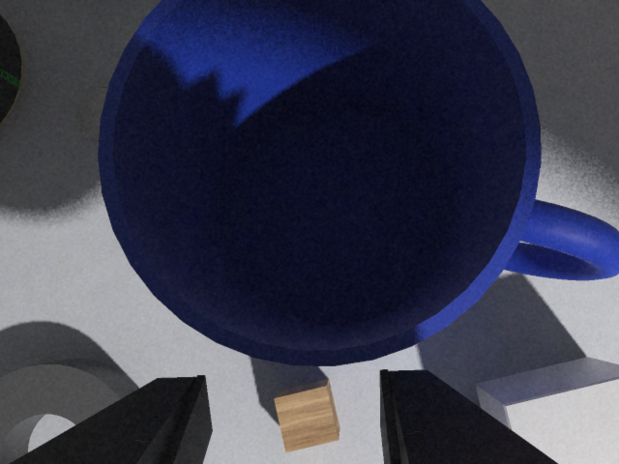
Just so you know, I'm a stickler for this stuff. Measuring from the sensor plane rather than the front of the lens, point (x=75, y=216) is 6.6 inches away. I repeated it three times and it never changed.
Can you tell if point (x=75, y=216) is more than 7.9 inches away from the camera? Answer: No.
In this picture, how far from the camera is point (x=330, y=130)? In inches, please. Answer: Around 6.4 inches.
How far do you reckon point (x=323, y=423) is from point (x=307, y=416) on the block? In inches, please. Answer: Around 0.2 inches.
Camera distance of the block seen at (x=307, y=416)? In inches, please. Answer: Around 5.6 inches.
